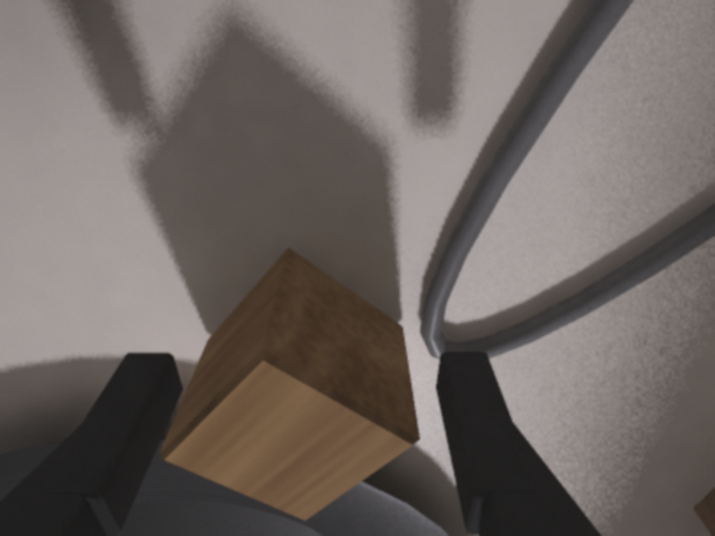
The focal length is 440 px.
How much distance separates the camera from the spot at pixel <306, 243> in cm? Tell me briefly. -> The camera sees the spot at pixel <306, 243> at a depth of 12.3 centimetres.
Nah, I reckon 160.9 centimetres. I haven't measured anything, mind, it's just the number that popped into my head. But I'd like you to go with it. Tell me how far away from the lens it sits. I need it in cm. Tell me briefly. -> Measured from the camera, the spot at pixel <306, 243> is 12.3 centimetres away.
